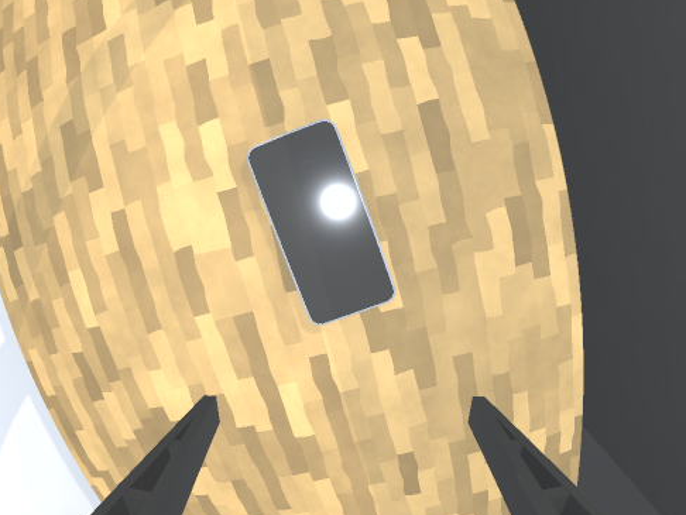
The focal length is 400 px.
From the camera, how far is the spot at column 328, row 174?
Its depth is about 306 mm.
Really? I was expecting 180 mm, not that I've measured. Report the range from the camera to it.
Roughly 306 mm from the viewpoint.
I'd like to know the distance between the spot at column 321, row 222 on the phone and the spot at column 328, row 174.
I get 38 mm.
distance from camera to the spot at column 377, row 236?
316 mm from the camera.
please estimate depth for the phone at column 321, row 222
I'd estimate 313 mm.
